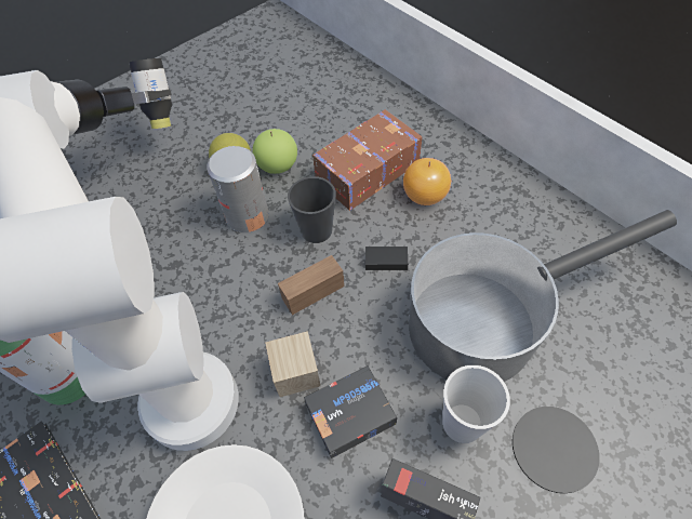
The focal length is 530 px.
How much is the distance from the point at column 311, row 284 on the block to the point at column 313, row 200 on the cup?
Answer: About 0.144 m
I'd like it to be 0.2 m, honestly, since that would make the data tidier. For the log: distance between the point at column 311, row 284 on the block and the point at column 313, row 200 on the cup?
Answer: About 0.144 m
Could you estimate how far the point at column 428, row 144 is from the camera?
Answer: About 0.886 m
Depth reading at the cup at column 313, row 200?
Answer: About 0.775 m
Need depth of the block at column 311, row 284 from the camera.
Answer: About 0.695 m
